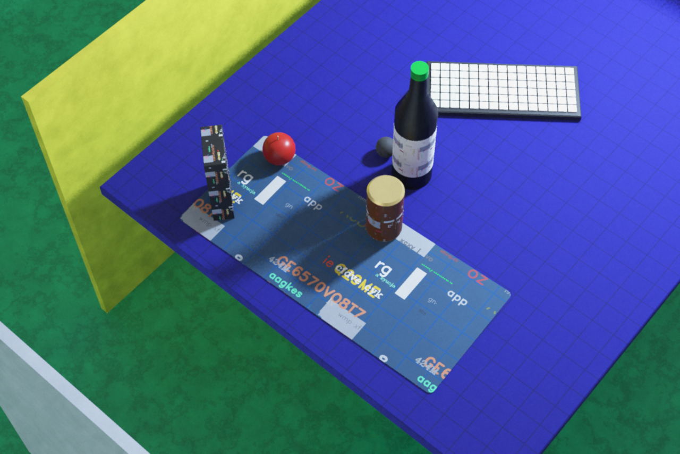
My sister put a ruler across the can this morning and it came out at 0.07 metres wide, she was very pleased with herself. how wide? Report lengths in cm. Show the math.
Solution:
Physical size = 7.0 cm (given)
Answer: 7.0 cm
